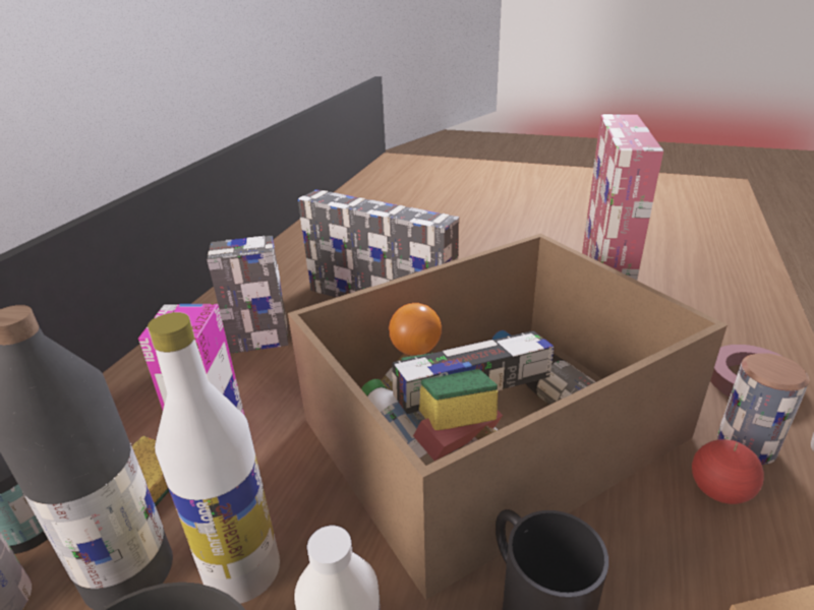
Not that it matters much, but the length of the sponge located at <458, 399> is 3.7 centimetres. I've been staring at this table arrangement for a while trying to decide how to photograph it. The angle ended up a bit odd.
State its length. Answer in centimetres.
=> 3.7 centimetres
